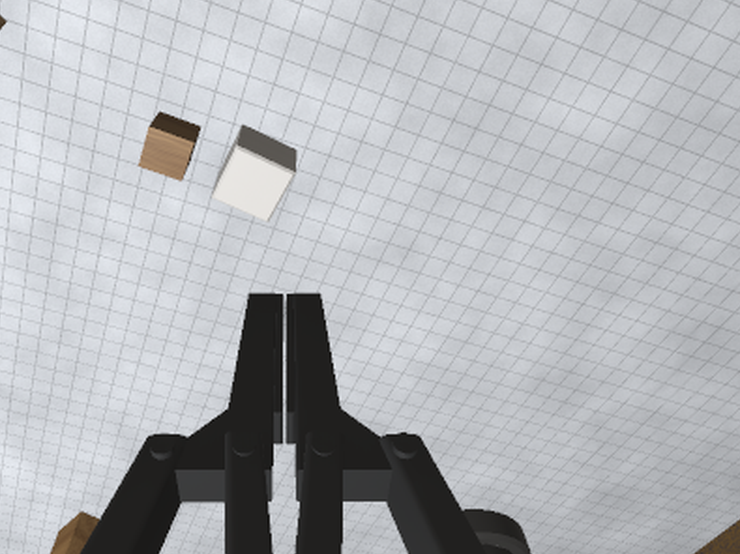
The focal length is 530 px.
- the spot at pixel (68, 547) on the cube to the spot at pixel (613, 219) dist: 41.1 centimeters.
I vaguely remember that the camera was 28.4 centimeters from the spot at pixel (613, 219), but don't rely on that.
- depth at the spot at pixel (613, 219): 28.8 centimeters.
